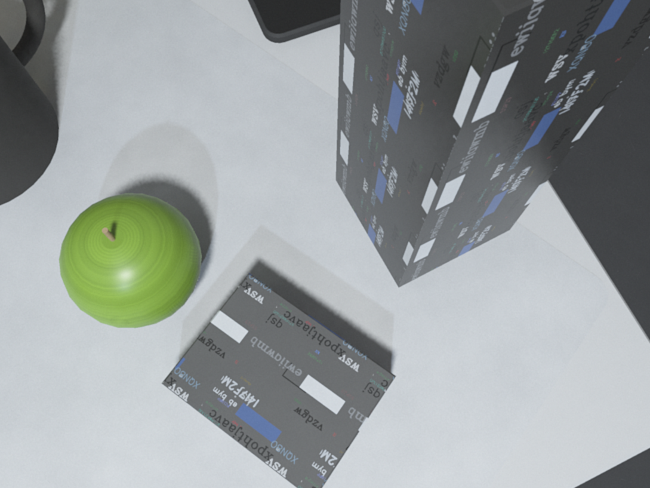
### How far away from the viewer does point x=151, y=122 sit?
14.2 inches

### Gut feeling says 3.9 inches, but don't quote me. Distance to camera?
14.2 inches

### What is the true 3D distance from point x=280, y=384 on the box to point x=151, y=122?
6.9 inches

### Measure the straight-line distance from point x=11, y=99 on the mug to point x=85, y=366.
5.4 inches

